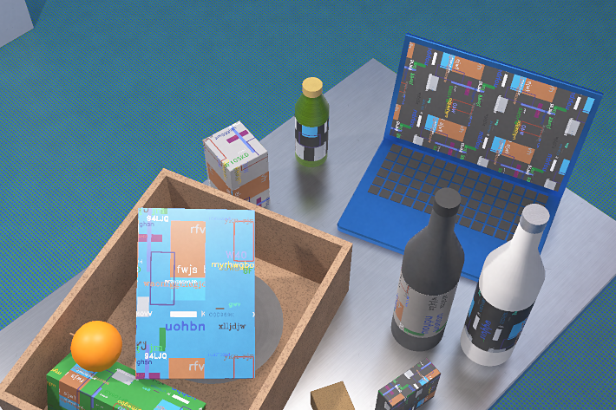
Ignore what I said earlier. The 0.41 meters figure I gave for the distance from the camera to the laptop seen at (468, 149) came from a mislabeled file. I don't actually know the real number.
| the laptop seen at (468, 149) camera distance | 1.36 meters |
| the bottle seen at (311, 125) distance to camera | 1.31 meters |
